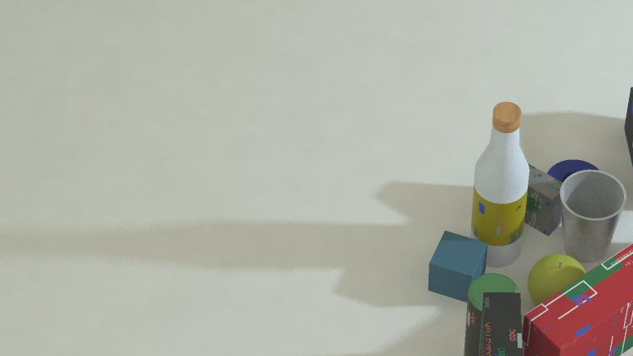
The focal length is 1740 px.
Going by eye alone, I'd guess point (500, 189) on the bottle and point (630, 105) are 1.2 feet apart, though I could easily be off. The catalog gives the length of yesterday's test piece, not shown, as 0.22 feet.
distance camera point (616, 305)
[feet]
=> I'd estimate 6 feet.
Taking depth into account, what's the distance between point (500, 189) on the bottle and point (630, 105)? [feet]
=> Looks like 0.9 feet.
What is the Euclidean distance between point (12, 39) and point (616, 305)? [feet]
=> approx 2.9 feet
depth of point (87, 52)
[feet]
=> Point (87, 52) sits about 7.3 feet away.
